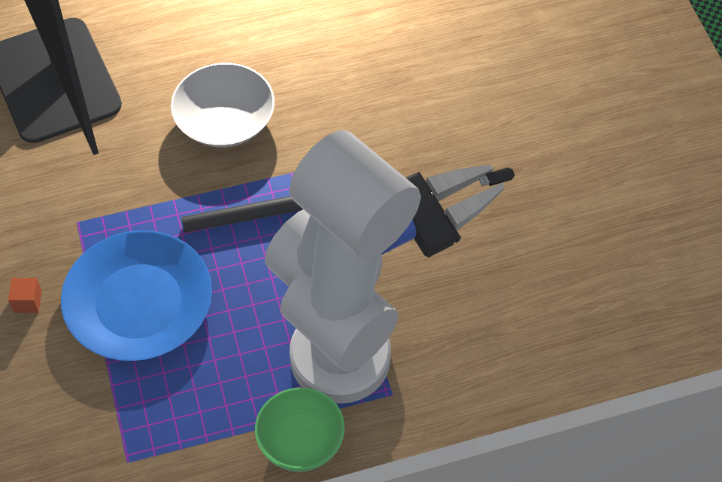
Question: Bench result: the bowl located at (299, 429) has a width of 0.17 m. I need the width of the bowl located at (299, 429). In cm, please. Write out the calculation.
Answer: Physical span ≈ 17.0 cm (given)
No estimate is needed, so the answer is 17.0 cm.
